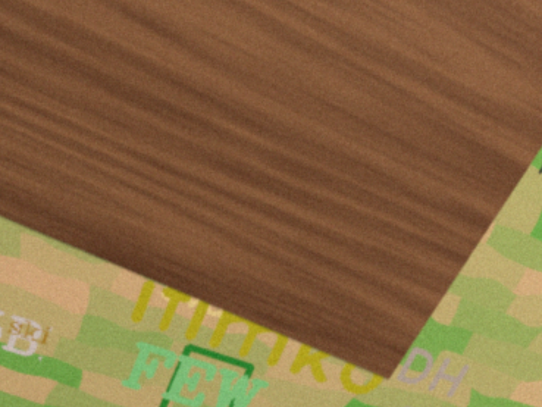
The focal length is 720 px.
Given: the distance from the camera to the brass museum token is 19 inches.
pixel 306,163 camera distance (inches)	9
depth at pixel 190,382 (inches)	9.8
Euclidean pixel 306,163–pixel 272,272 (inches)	1.5
